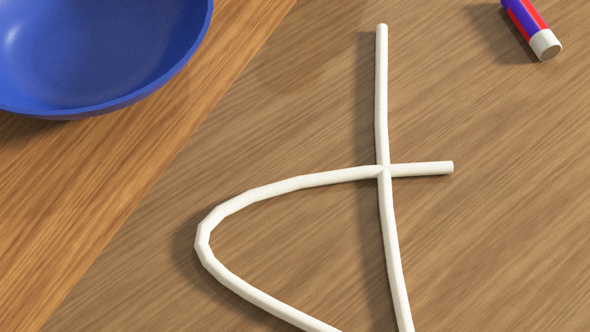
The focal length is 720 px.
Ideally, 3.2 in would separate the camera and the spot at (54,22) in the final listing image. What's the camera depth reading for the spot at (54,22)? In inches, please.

The spot at (54,22) sits about 17 in away.

